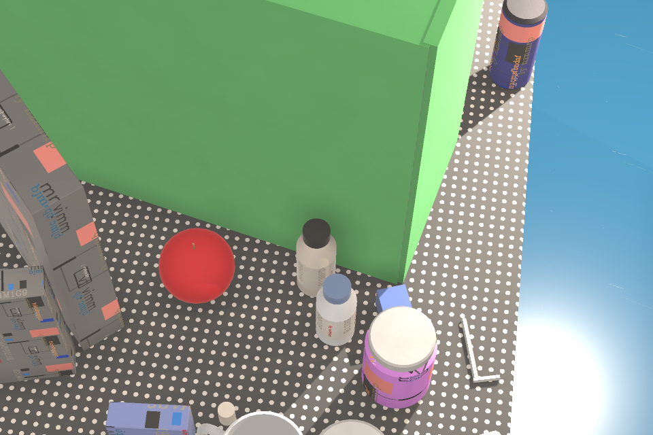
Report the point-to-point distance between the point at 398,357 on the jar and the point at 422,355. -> About 2 centimeters
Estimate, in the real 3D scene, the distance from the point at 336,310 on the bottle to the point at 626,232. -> About 101 centimeters
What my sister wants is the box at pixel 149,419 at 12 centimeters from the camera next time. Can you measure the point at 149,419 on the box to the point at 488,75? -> About 63 centimeters
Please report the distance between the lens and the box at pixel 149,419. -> About 120 centimeters
